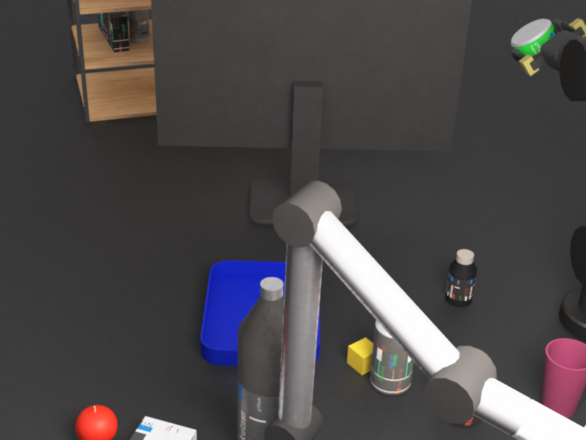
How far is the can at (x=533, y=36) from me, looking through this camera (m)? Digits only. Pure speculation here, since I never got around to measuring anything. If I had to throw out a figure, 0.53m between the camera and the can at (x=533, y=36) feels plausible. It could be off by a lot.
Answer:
1.82
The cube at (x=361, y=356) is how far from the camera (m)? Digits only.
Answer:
1.56
